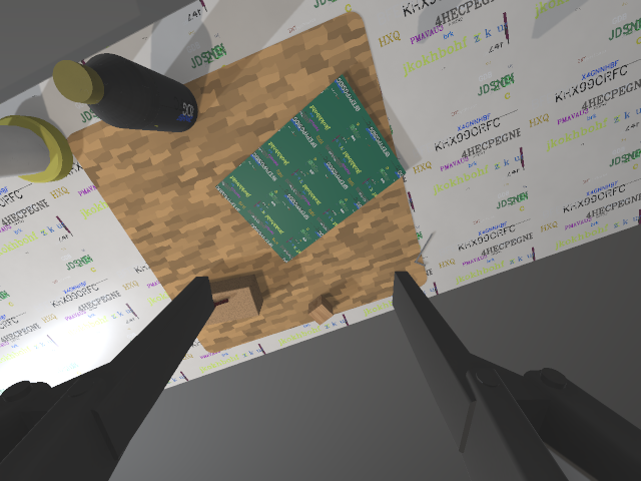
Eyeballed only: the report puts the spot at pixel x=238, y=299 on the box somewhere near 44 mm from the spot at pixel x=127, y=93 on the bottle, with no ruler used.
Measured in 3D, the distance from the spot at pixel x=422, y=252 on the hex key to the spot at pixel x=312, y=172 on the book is 231 mm.
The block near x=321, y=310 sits 456 mm from the camera.
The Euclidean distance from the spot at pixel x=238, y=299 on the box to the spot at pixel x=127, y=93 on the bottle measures 300 mm.
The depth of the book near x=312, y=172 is 391 mm.
